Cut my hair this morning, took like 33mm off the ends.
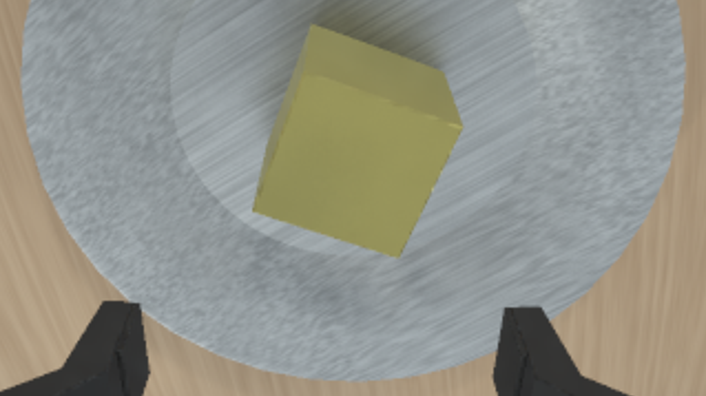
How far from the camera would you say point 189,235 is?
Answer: 254mm
